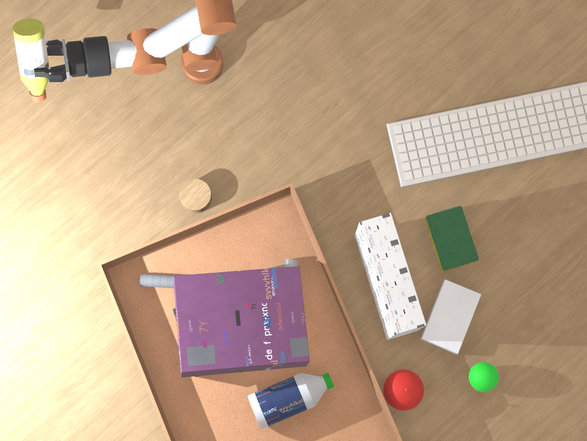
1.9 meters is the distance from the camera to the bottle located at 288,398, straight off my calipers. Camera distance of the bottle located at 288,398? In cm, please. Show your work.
Distance from the camera = 190.0 cm, as given
So the depth is 190.0 cm.
